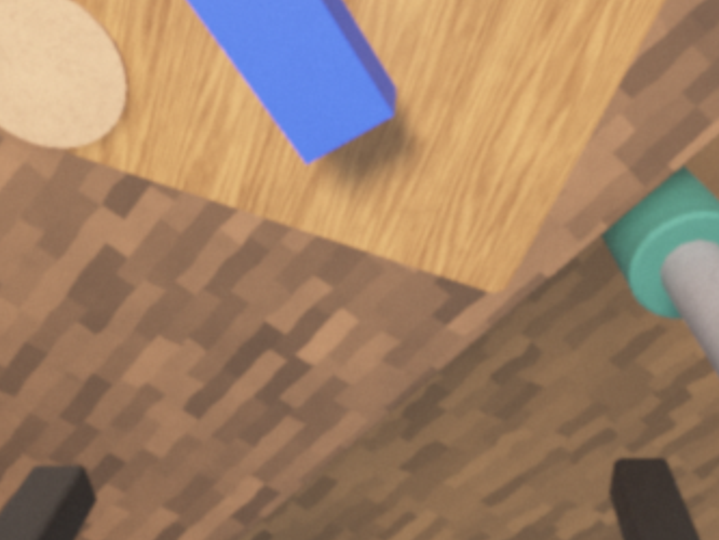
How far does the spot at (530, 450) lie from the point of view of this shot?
approx. 1596 mm

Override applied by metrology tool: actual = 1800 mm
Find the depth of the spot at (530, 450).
1800 mm

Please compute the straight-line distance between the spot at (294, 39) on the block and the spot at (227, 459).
approx. 438 mm

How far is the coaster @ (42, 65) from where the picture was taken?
approx. 432 mm

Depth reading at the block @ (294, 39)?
approx. 348 mm

